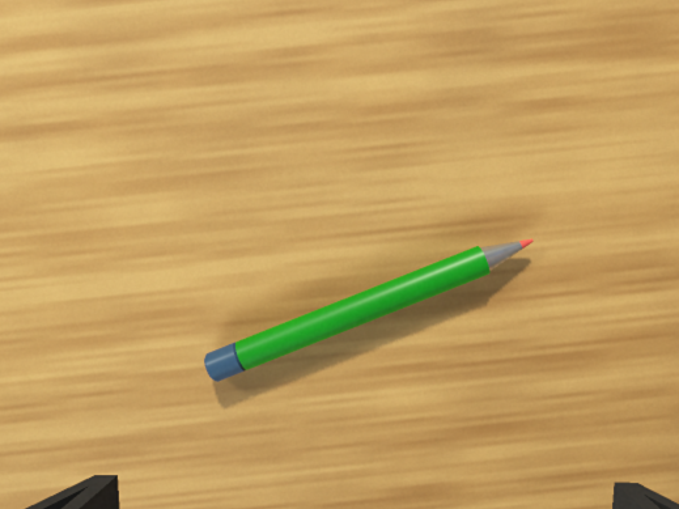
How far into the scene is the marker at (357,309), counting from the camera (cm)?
Looks like 20.2 cm.
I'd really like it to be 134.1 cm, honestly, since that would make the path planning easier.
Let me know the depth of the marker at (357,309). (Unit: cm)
Somewhere near 20.2 cm.
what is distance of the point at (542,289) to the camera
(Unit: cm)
Approximately 21.1 cm.
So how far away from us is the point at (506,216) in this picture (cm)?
Maybe 21 cm.
